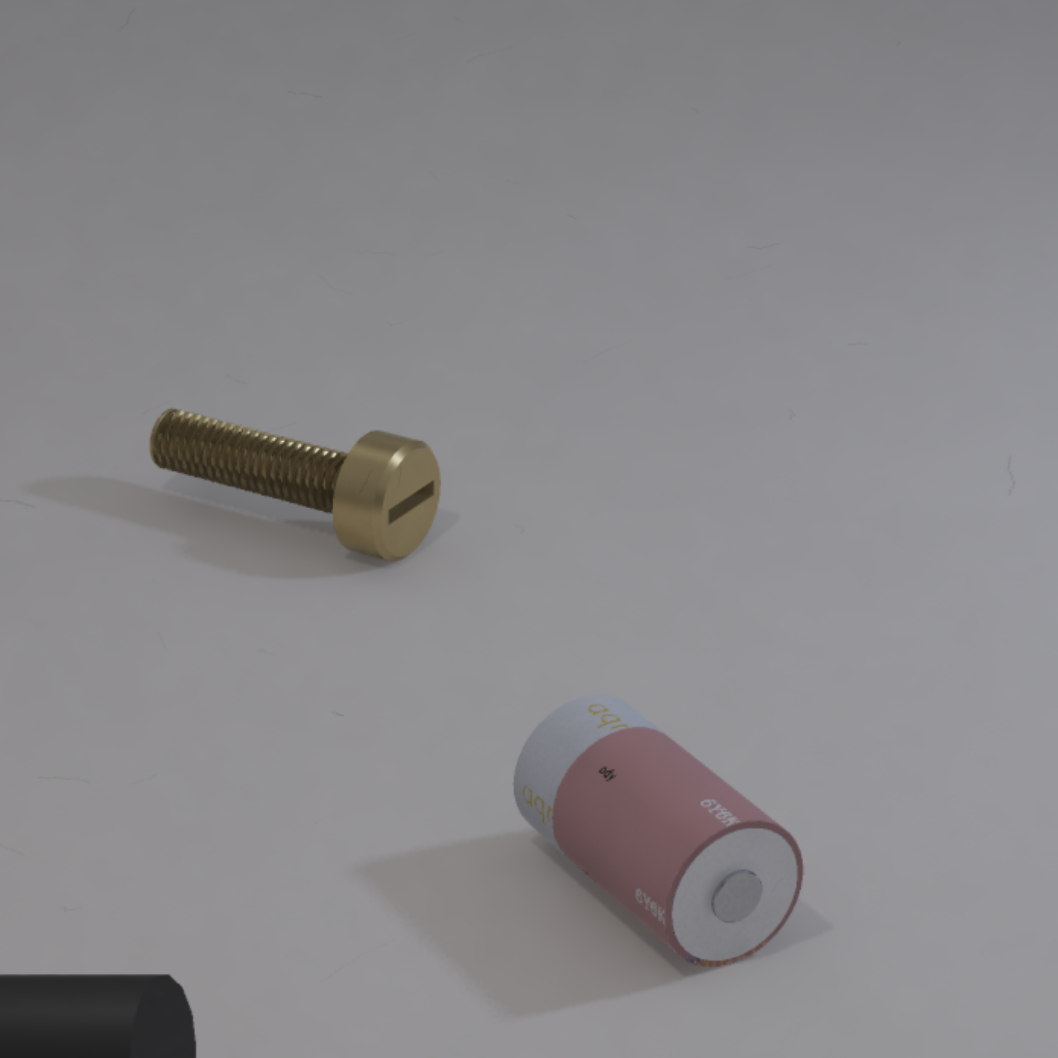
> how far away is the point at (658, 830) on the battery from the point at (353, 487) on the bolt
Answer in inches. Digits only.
7.4
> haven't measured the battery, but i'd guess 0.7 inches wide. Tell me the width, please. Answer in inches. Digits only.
1.3
